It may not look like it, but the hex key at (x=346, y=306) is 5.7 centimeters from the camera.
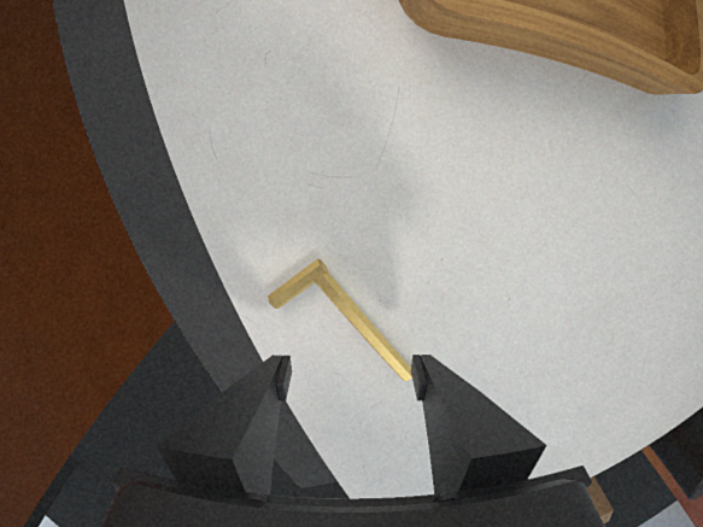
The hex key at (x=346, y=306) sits 5.7 centimeters from the camera.
